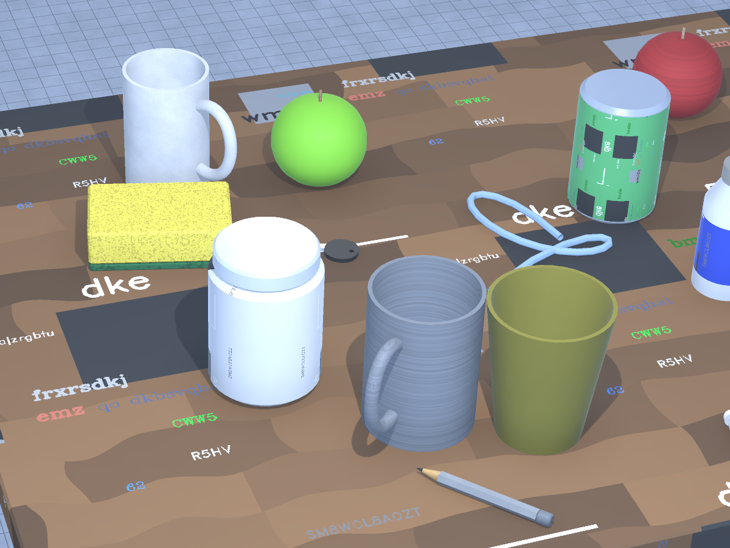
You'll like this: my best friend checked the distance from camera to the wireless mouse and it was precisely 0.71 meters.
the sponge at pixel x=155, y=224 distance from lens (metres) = 1.59
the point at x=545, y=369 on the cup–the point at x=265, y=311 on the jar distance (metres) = 0.2
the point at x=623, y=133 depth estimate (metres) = 1.62
